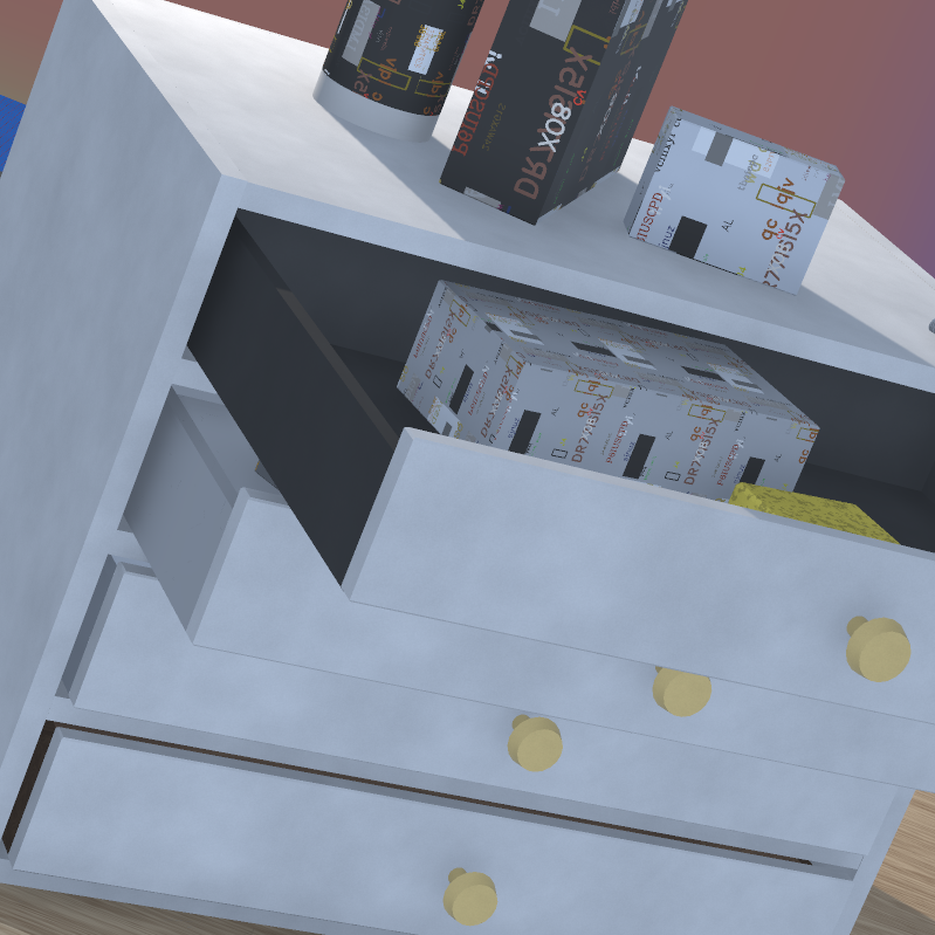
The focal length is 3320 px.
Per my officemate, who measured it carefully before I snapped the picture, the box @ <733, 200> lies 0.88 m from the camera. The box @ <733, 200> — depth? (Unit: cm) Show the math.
Depth = 88.0 cm (as stated)
No estimate is needed, so the answer is 88.0 cm.
